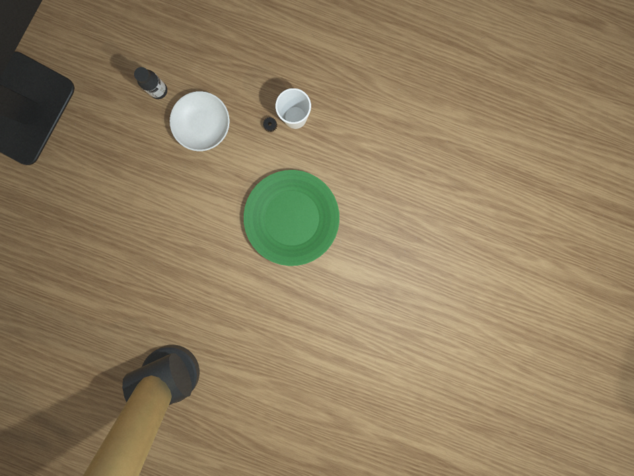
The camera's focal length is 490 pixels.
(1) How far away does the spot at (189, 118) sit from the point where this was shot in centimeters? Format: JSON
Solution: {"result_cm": 110.3}
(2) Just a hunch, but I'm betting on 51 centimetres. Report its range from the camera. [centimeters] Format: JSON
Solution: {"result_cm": 110.3}
